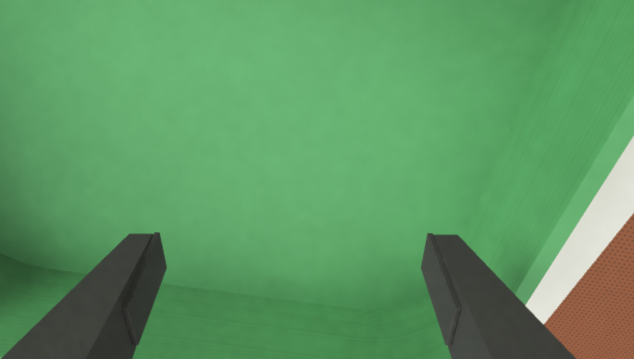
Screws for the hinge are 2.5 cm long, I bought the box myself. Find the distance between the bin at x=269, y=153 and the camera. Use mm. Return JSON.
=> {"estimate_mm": 214}
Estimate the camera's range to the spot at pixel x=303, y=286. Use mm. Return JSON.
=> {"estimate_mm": 271}
